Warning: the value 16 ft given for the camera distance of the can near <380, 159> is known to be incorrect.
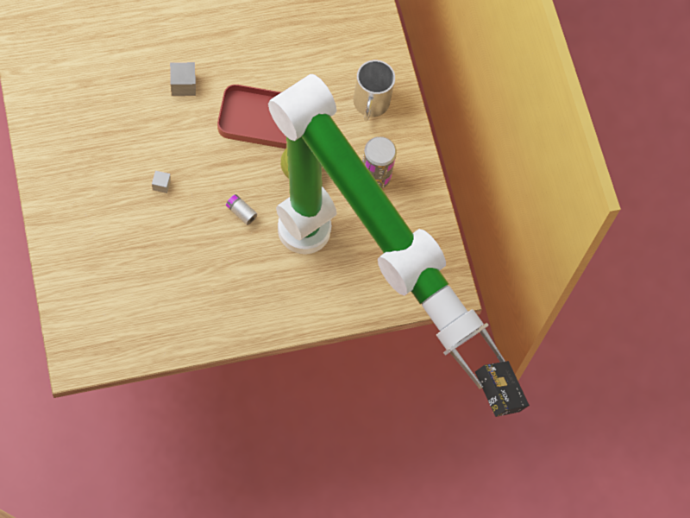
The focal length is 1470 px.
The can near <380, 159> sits 9.8 ft from the camera.
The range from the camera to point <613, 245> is 12.3 ft.
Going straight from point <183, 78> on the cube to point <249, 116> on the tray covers 0.5 ft.
